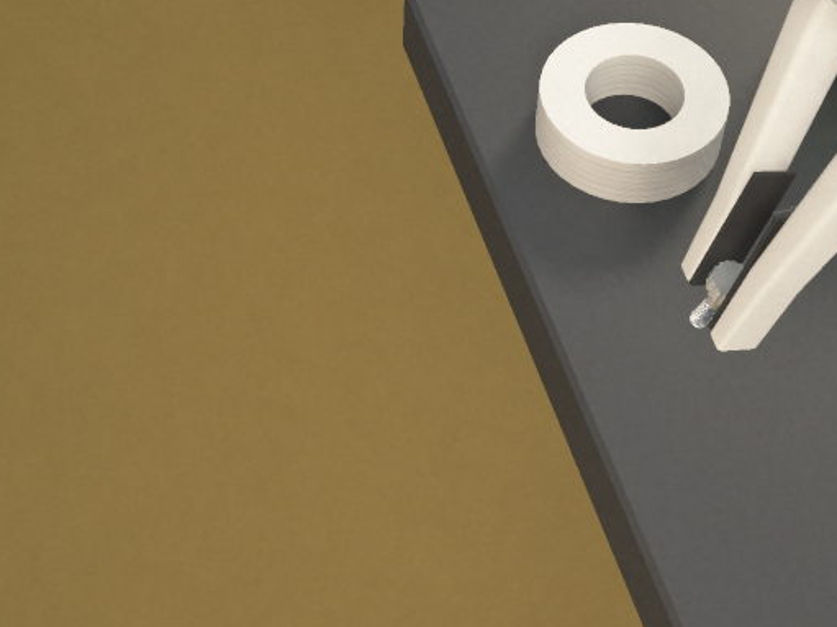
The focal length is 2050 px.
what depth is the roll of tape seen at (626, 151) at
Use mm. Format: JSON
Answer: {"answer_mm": 634}
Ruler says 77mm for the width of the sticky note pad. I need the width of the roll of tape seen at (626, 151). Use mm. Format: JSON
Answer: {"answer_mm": 59}
